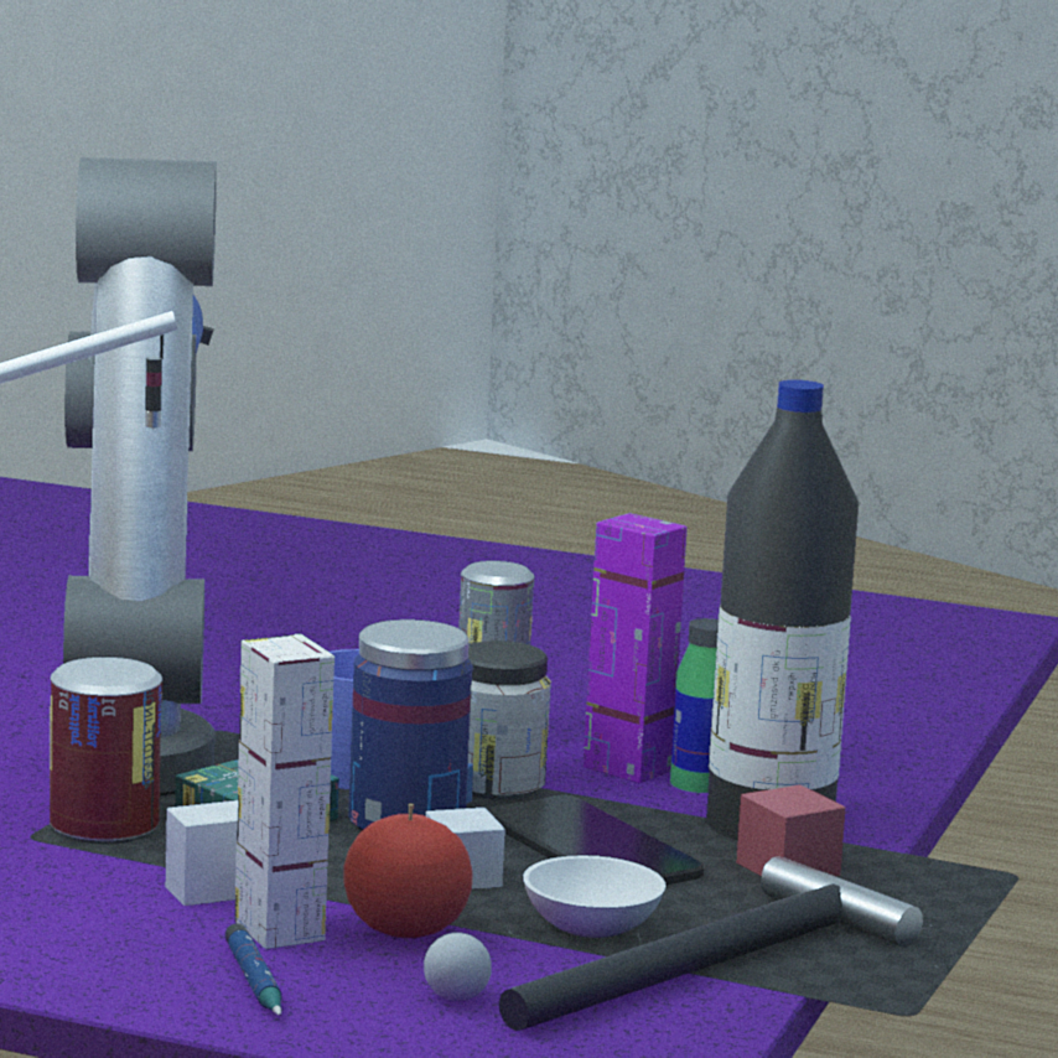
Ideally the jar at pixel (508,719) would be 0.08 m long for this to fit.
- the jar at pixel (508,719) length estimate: 0.11 m
